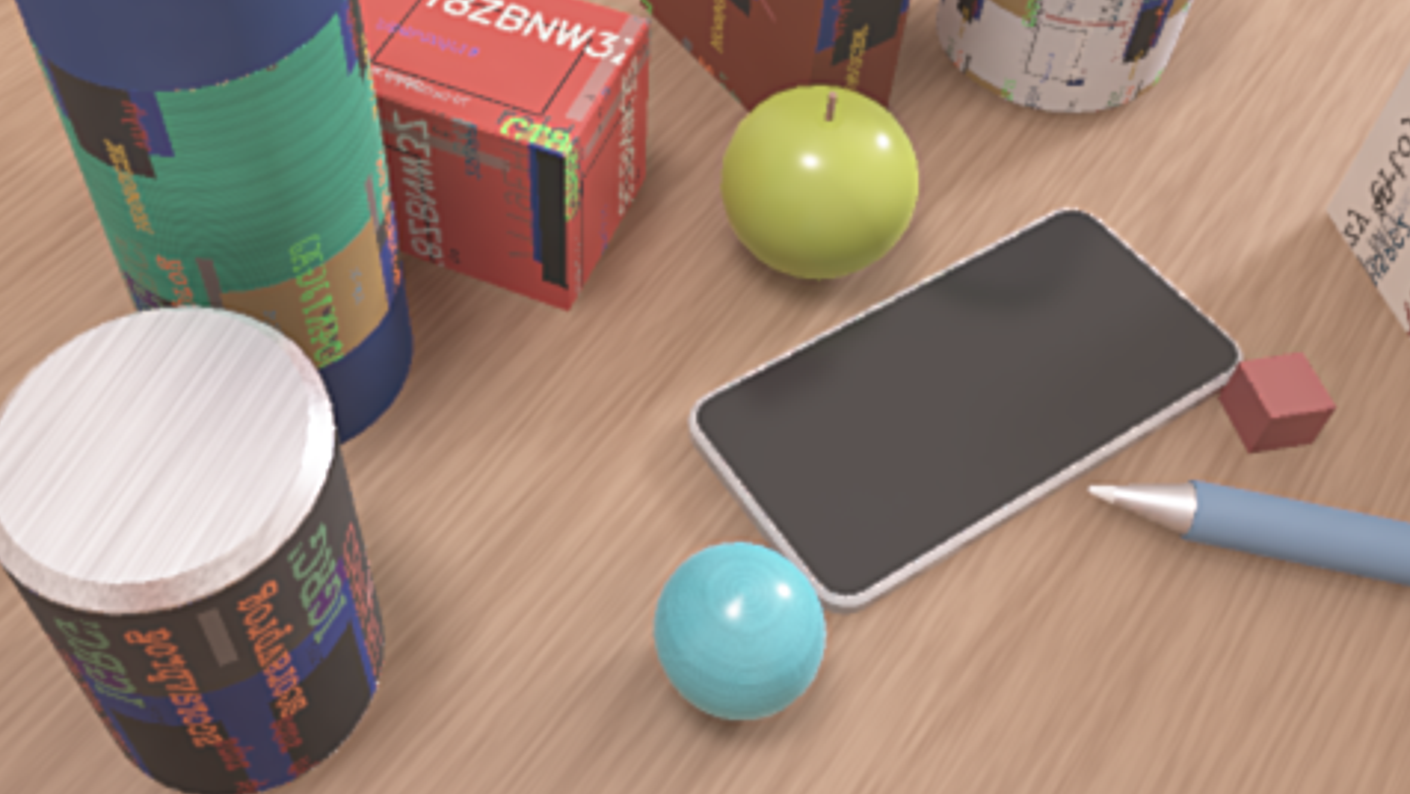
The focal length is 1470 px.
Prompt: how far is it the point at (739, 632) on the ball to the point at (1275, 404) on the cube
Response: about 17.6 centimeters

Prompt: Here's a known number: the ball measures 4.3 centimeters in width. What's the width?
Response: 4.3 centimeters

